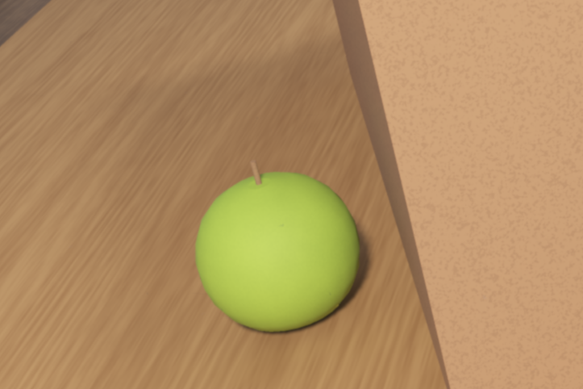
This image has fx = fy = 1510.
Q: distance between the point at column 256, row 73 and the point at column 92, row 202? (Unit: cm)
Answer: 17.1 centimetres or so.
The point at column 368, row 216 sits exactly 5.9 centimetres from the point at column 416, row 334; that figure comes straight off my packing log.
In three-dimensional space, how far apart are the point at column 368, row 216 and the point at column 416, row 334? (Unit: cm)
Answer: 5.9 centimetres, as you mentioned.
